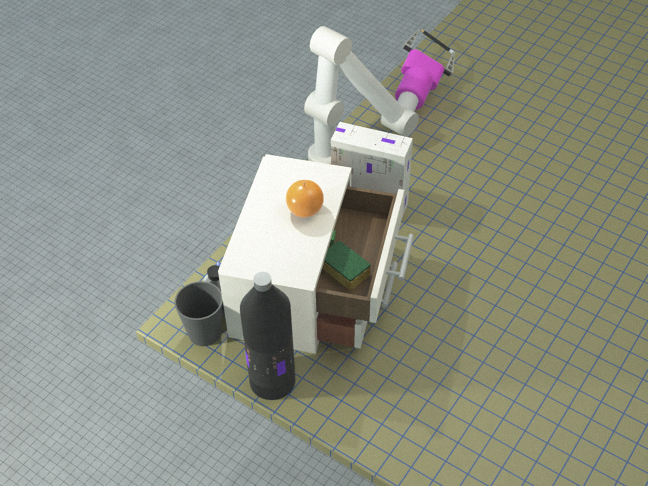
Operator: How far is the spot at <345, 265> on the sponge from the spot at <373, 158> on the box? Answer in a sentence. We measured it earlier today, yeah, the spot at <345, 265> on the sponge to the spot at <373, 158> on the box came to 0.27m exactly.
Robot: The Euclidean distance from the spot at <345, 265> on the sponge to the spot at <373, 158> on the box measures 0.27m.
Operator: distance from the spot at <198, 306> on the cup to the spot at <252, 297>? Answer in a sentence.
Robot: Going straight from the spot at <198, 306> on the cup to the spot at <252, 297> covers 0.31m.
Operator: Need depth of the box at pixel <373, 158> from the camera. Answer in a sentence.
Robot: The box at pixel <373, 158> has a depth from the camera of 1.99m.
